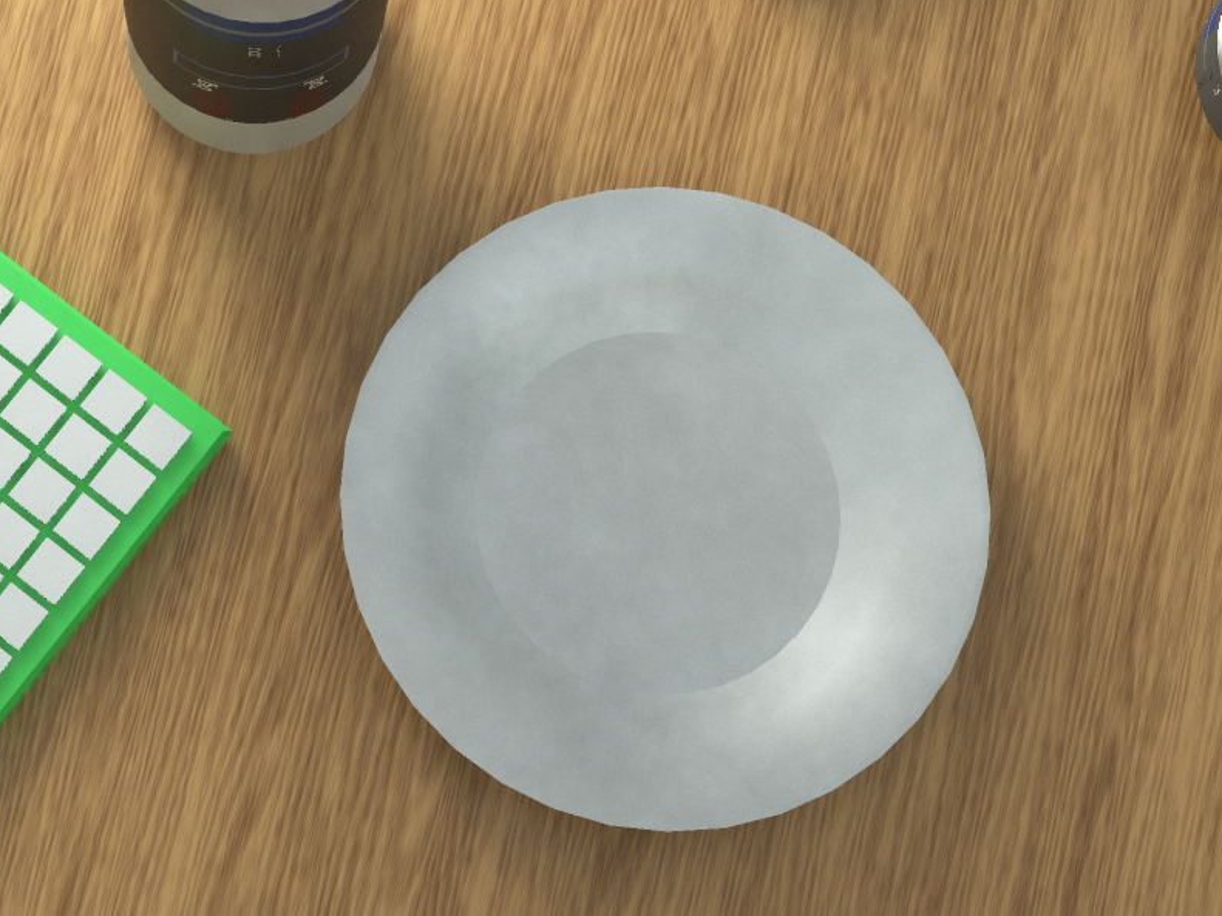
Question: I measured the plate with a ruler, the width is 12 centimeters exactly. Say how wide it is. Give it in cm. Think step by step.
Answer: Actual size ≈ 12.0 cm, as given
No estimate is needed, so the answer is 12.0 cm.
